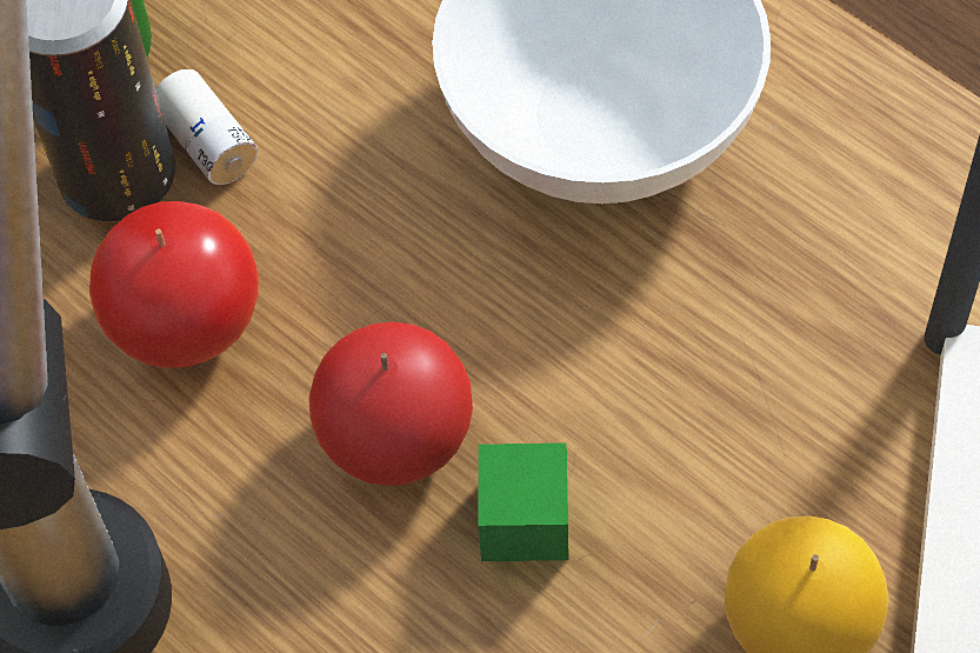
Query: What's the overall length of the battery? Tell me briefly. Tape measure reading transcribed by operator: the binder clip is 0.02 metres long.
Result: About 0.056 metres, I think.
